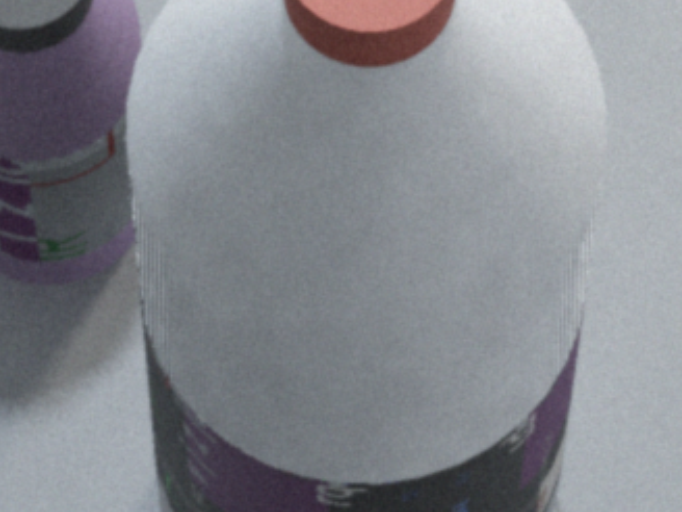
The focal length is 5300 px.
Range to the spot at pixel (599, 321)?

1205 mm

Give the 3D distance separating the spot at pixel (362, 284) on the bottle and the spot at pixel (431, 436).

70 mm

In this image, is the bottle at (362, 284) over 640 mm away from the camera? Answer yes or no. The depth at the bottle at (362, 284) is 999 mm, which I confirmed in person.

Yes

